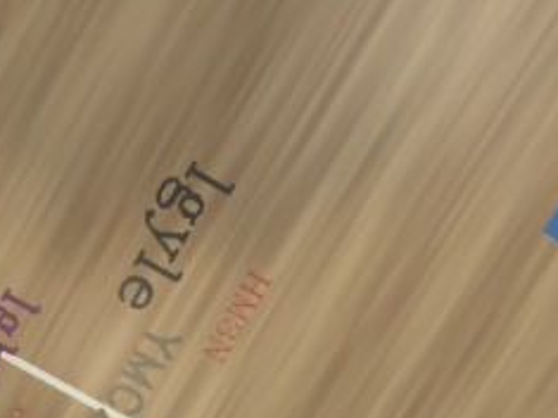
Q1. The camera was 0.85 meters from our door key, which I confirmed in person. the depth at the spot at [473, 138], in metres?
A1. 0.213 meters

